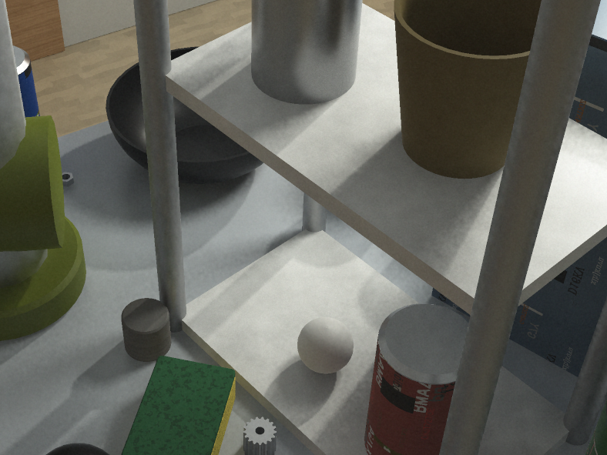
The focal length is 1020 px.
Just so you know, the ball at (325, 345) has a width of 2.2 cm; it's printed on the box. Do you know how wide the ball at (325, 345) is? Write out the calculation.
Actual span = 2.2 cm (your figure)
No estimate is needed, so the answer is 2.2 cm.
